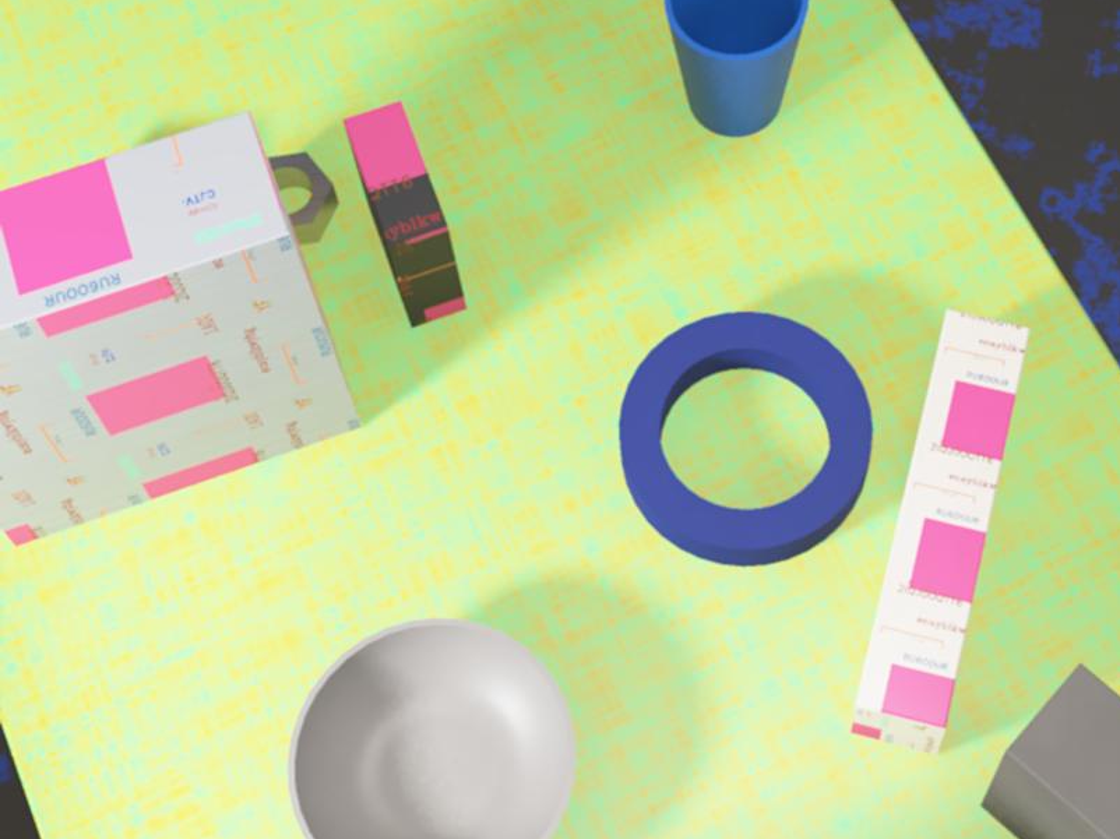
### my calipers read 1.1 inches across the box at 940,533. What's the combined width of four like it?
4.4 inches

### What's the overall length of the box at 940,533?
~5.6 inches

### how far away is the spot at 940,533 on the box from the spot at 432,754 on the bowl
~7 inches

